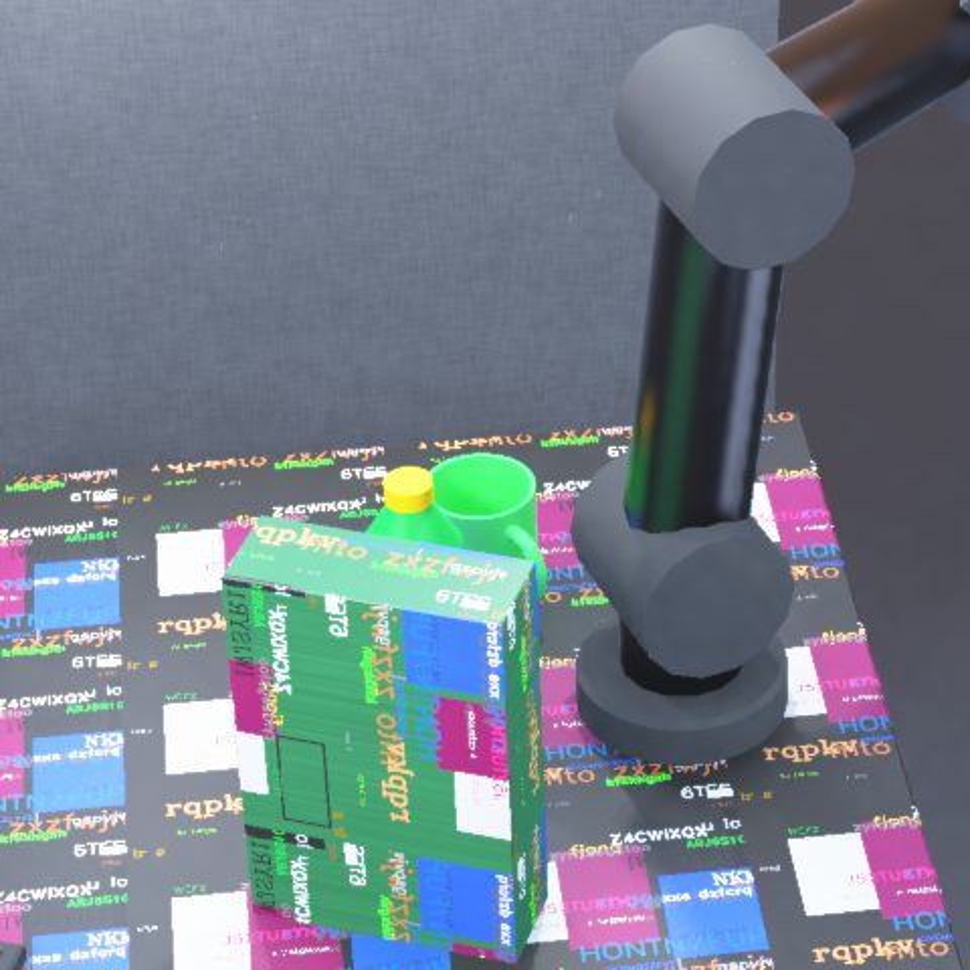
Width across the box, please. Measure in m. ~0.17 m
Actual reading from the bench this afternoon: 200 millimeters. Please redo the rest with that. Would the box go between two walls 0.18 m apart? no
